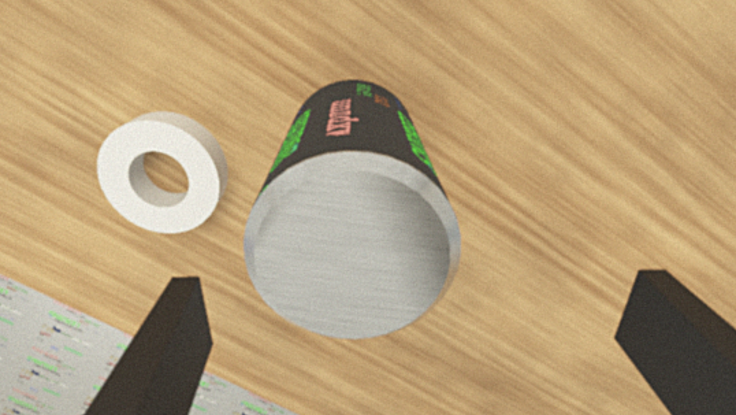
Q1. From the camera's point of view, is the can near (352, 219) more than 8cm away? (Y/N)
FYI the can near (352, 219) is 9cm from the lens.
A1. Y

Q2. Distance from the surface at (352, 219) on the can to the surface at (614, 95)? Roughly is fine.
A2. About 13cm

